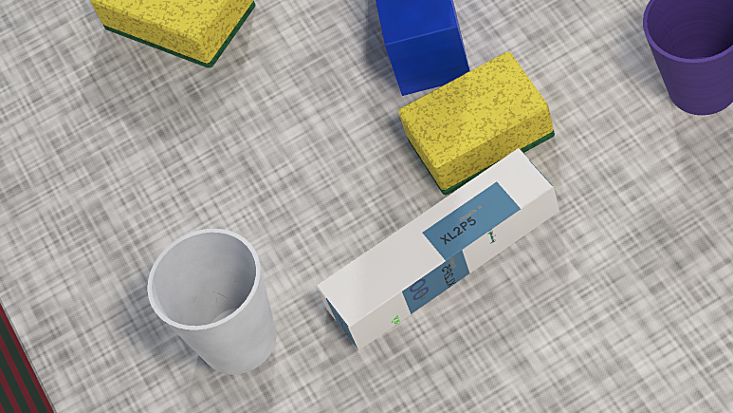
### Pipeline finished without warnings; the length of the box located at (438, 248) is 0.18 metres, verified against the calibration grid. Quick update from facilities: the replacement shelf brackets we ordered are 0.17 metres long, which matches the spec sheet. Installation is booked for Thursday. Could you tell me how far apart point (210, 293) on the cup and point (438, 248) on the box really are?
~0.17 metres.

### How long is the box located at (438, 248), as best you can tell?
0.18 metres.

